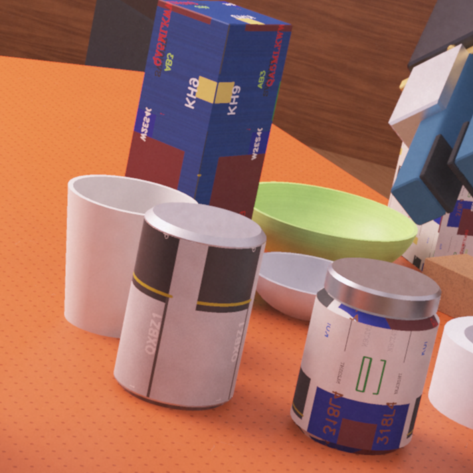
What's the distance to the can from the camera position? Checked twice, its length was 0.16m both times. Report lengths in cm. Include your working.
Actual size = 16.0 cm (as stated)
Opposite edges: (169, 407), (209, 206)
Size in the image = √((209 − 169)² + (407 − 206)²) = 205 px
Focal length ≈ 1810 px
Distance from the camera = focal length × actual size ÷ size in the image = 1810 × 16.0 ÷ 205 = 141.3 cm
